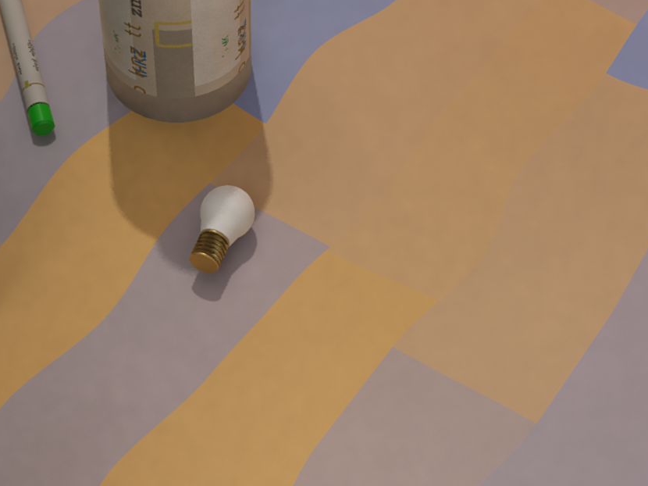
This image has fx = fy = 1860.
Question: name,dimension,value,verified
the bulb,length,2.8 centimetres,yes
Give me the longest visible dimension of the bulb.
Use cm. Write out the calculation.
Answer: True span = 2.8 cm, as given
No estimate is needed, so the answer is 2.8 cm.
